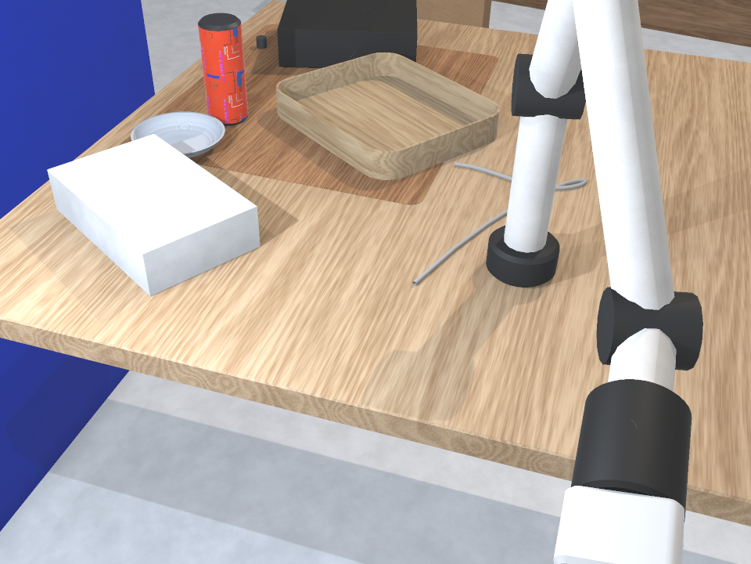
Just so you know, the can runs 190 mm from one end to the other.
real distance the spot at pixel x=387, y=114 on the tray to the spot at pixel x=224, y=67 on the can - 308 mm.
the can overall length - 190 mm.
